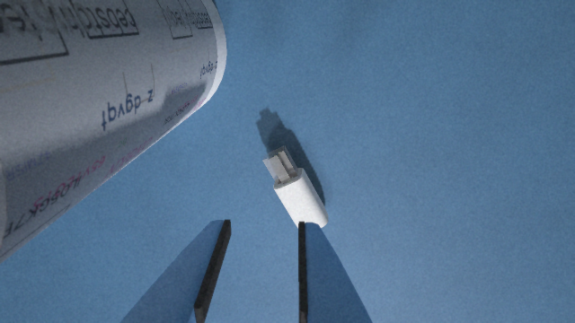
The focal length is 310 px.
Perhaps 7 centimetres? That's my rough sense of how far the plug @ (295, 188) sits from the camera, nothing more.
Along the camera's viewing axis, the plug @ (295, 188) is 15 centimetres out.
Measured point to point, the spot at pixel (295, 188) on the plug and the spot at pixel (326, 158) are 2 centimetres apart.
